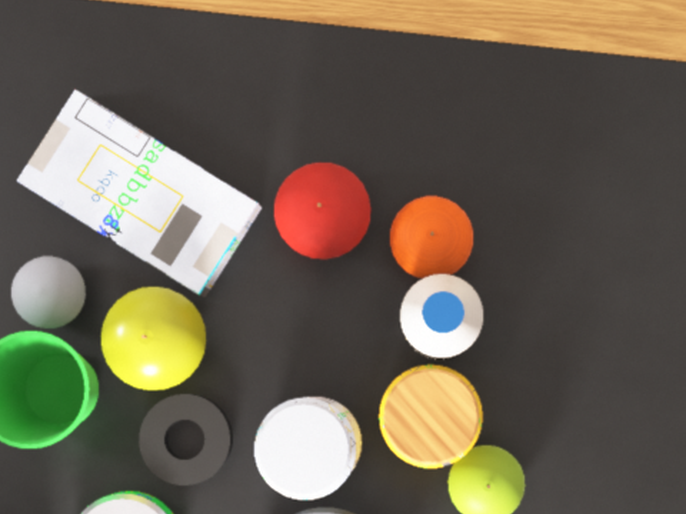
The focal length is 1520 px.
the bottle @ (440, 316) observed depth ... 107 centimeters
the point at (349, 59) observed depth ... 124 centimeters
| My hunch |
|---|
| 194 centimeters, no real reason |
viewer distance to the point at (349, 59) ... 124 centimeters
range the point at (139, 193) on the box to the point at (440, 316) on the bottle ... 28 centimeters
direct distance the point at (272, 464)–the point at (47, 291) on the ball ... 23 centimeters
